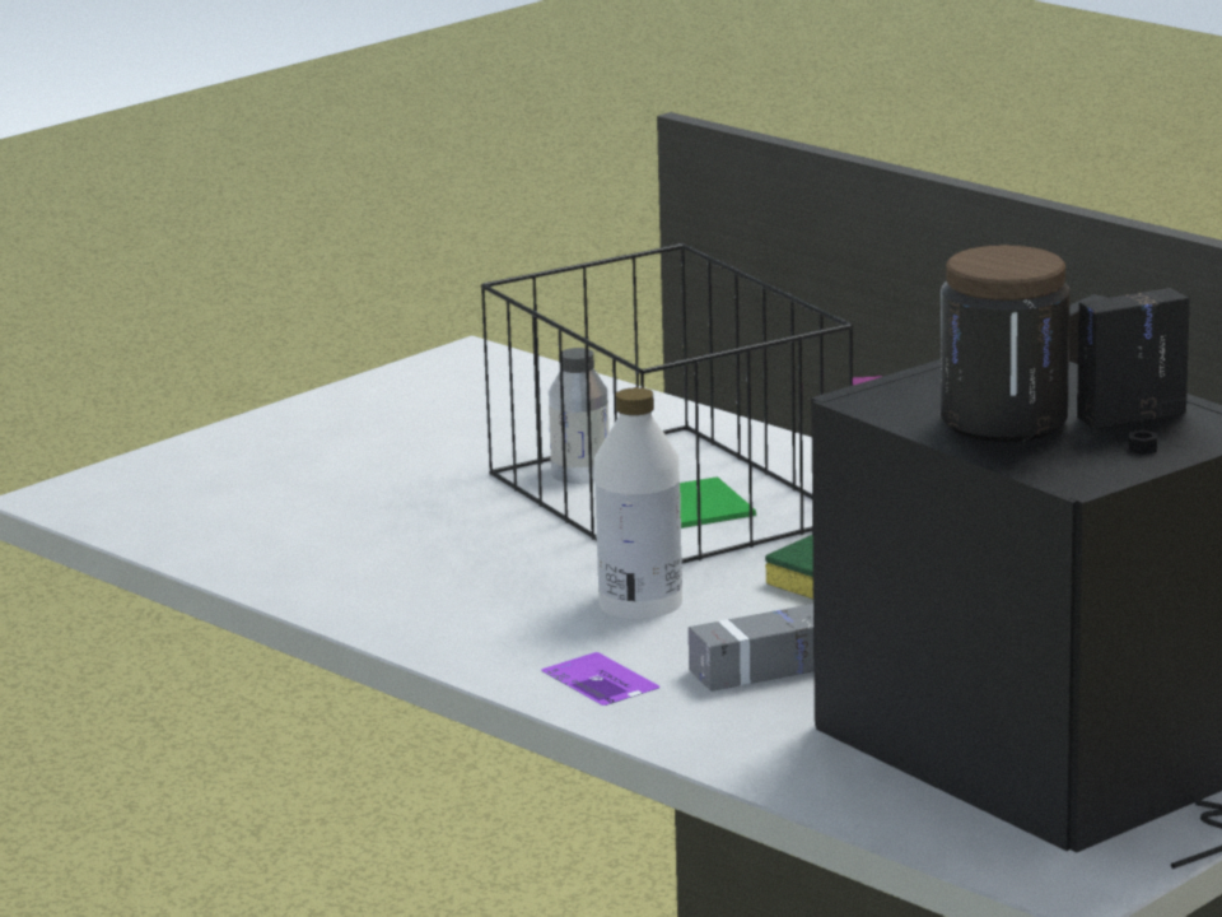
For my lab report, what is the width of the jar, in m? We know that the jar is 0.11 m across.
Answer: It's 0.11 m.
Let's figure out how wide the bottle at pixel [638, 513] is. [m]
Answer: 0.08 m wide.
